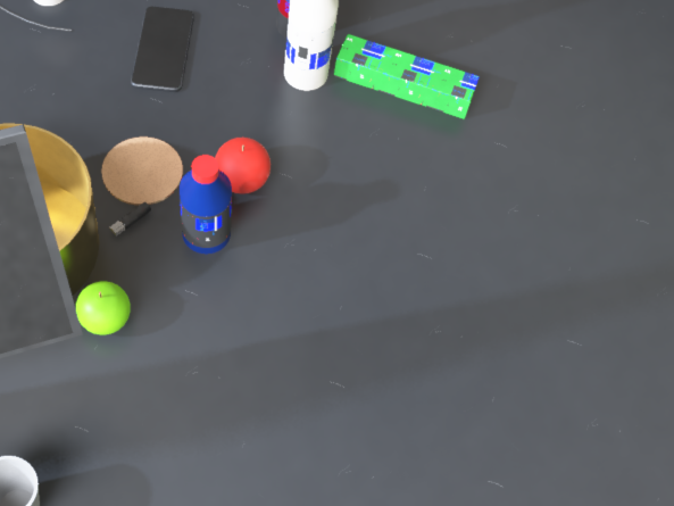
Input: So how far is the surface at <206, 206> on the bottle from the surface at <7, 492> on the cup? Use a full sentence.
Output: The direct distance between the surface at <206, 206> on the bottle and the surface at <7, 492> on the cup works out to 0.38 metres.
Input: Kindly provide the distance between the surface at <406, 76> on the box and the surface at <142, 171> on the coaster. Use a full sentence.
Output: From the surface at <406, 76> on the box to the surface at <142, 171> on the coaster it is 0.371 metres.
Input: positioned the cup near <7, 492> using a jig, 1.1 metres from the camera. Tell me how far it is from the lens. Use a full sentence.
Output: The camera is separated from the cup near <7, 492> by 1.1 metres.
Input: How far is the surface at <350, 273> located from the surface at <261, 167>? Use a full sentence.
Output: The Euclidean distance from the surface at <350, 273> to the surface at <261, 167> measures 0.177 metres.
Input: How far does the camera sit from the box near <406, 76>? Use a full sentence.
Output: The range from the camera to the box near <406, 76> is 1.404 metres.
